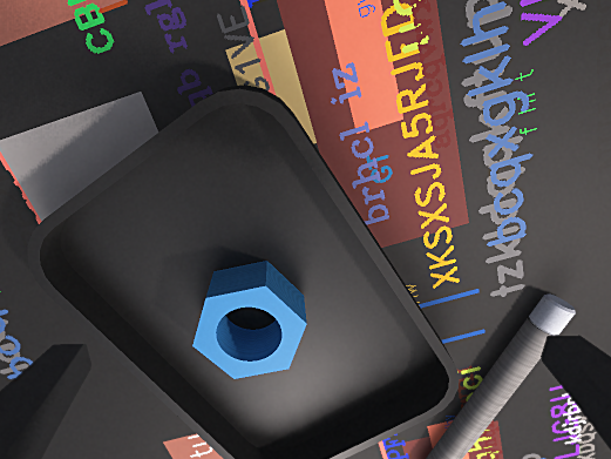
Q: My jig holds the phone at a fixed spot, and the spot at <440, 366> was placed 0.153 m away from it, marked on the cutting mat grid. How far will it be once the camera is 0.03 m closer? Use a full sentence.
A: That comes to 0.123 m.
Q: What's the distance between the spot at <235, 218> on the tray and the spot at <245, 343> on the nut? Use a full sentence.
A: As the crow flies, the spot at <235, 218> on the tray to the spot at <245, 343> on the nut is 0.043 m.
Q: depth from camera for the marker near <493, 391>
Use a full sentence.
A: Seen from the camera, the marker near <493, 391> lies at a depth of 0.156 m.
